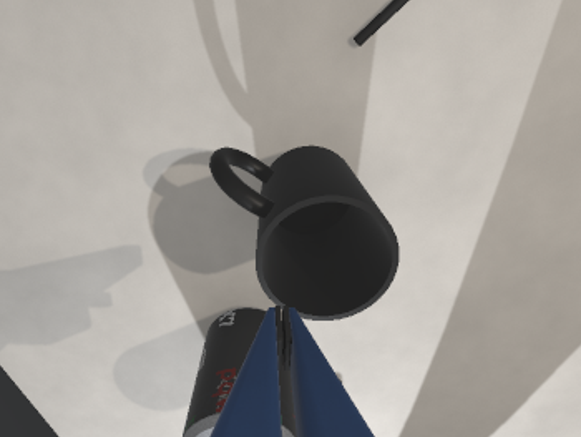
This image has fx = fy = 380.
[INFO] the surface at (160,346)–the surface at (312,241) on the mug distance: 6.6 inches.
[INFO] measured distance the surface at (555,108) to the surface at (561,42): 1.5 inches.
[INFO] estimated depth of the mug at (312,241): 10.4 inches.
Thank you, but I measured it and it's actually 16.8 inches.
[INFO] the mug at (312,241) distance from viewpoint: 16.8 inches.
